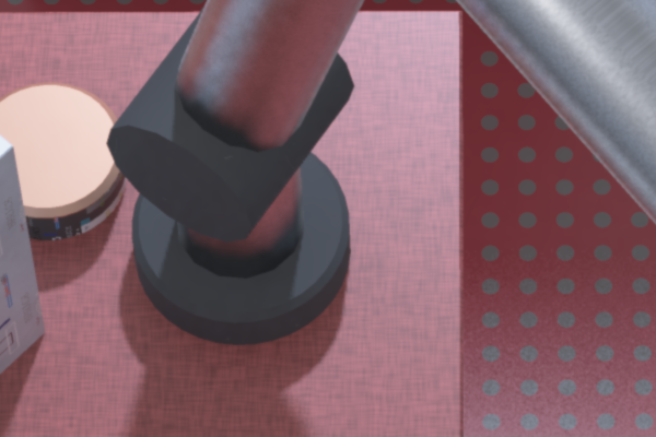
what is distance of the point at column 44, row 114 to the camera 2.71 meters.
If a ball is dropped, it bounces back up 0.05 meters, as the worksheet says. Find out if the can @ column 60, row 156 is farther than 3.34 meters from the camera Nope.
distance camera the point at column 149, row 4 3.81 meters.
